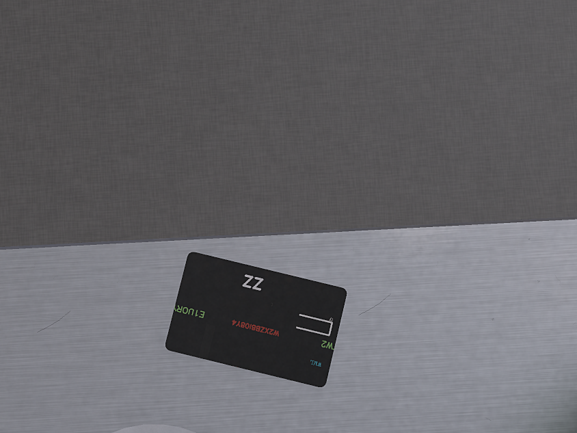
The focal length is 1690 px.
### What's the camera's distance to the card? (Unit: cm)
88.2 centimeters, roughly.

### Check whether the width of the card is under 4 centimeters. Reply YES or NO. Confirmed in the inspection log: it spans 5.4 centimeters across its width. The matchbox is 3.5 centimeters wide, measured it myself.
NO.

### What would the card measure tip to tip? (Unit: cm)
It's 8.6 centimeters long.

